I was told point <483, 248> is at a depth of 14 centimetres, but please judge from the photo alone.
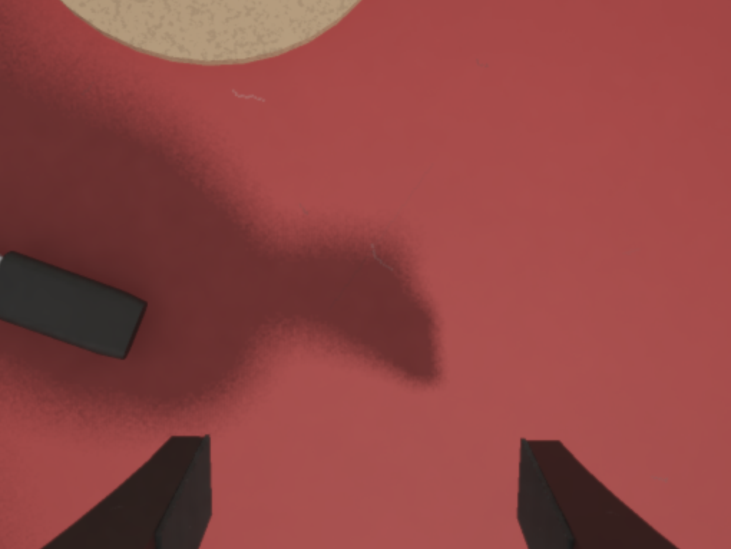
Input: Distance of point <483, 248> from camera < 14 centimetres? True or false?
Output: False.
